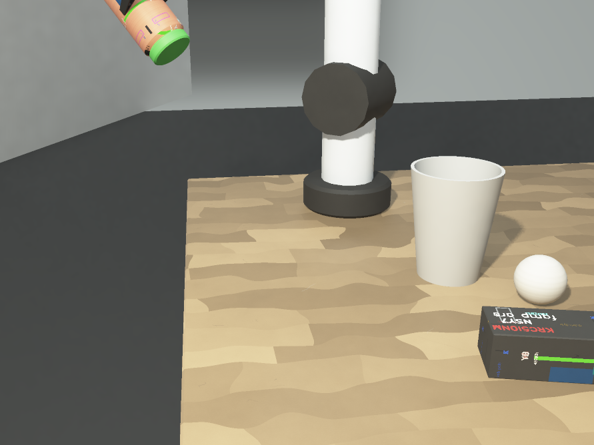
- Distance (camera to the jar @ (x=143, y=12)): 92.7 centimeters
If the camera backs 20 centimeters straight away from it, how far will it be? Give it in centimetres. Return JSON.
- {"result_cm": 112.7}
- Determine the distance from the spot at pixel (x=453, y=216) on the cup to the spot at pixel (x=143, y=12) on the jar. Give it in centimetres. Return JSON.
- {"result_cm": 56}
